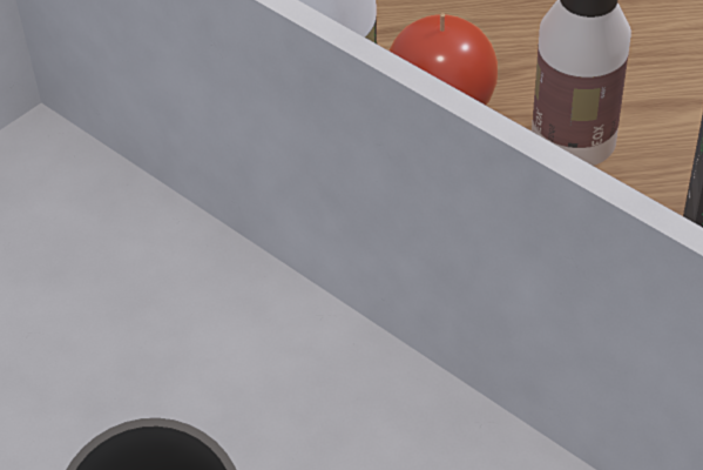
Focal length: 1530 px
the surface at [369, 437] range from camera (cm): 71.1
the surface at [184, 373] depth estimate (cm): 74.2
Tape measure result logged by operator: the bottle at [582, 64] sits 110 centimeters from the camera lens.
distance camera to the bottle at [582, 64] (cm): 110
